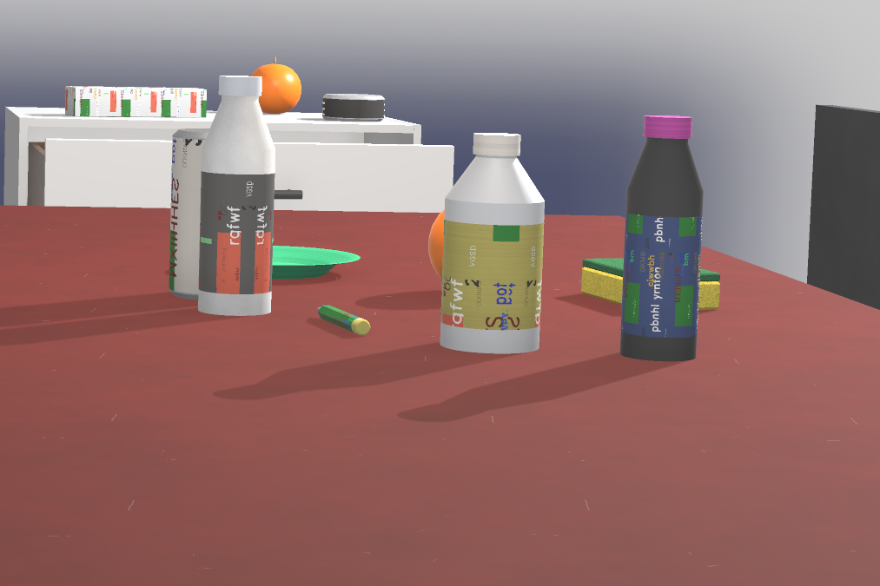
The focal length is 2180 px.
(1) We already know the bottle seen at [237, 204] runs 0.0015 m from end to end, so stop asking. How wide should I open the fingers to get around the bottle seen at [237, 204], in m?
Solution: about 0.05 m
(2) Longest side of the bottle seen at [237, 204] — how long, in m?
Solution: About 0.17 m, going by the photo. Is 0.0015 m a typo?
